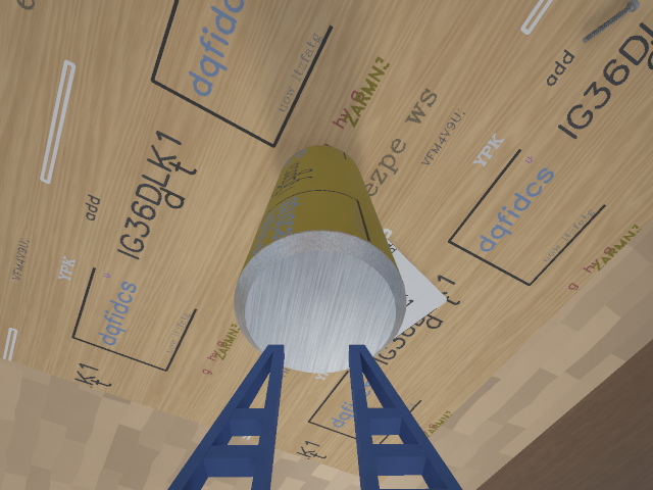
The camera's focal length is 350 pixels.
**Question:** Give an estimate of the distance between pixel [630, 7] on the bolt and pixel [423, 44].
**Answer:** About 10.5 cm.

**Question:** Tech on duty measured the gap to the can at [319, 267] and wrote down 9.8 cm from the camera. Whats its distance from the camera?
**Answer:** 9.8 cm.

